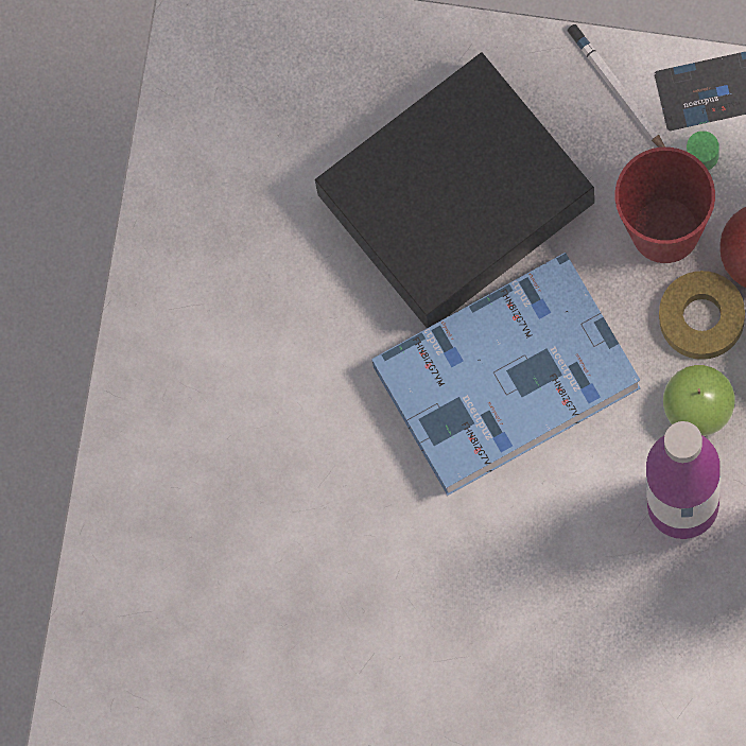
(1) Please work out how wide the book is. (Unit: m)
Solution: about 0.13 metres
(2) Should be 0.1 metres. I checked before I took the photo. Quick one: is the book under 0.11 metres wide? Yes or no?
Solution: yes
